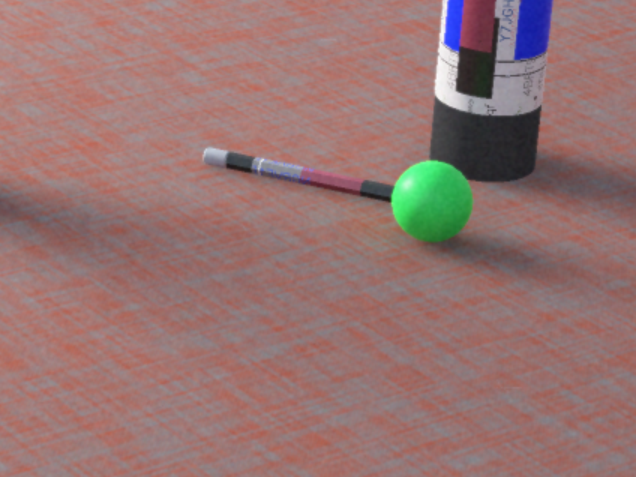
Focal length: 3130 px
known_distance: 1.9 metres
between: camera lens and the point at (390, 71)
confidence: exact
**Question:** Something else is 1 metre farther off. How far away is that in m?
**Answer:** That would be 2.9 metres.

